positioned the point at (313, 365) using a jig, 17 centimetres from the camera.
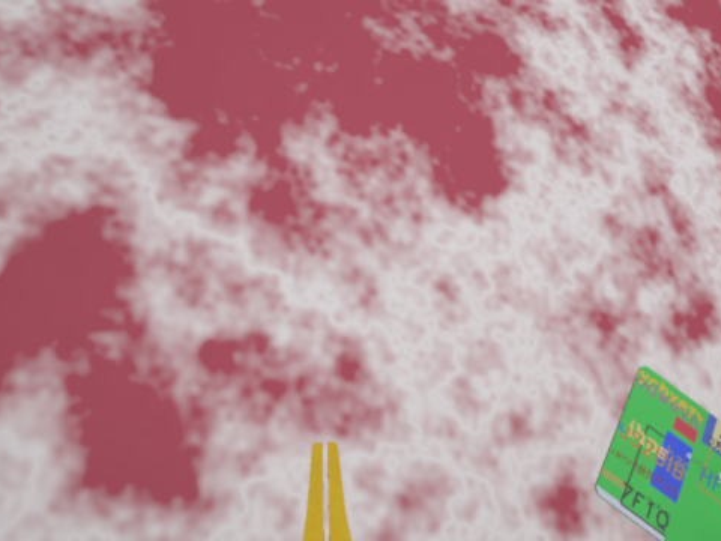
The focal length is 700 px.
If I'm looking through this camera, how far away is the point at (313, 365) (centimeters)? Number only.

17

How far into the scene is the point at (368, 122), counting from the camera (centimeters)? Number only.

20.3

